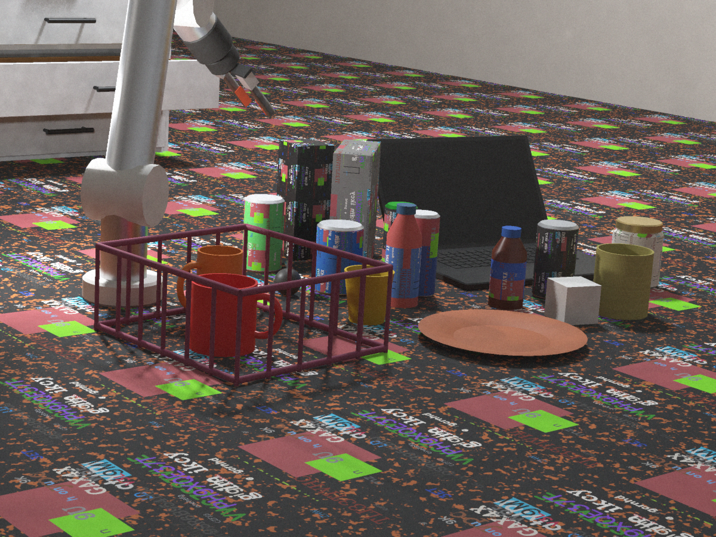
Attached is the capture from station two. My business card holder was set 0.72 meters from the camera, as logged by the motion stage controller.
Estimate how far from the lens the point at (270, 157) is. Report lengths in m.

3.68

